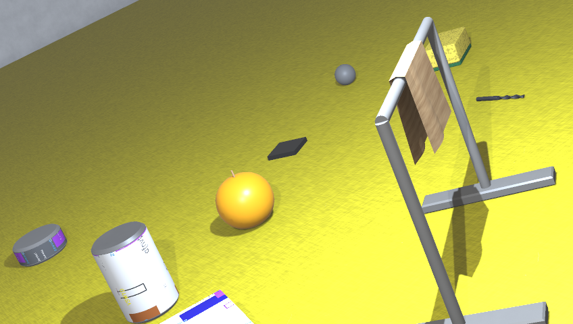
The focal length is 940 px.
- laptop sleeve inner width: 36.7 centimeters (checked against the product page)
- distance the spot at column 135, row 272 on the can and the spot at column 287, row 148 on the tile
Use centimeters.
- ~46.8 centimeters.
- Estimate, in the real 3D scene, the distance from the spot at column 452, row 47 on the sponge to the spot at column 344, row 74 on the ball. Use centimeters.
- ~22.7 centimeters.
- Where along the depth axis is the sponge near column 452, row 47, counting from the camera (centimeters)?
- ~160.5 centimeters.
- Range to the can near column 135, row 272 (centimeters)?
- ~114.3 centimeters.
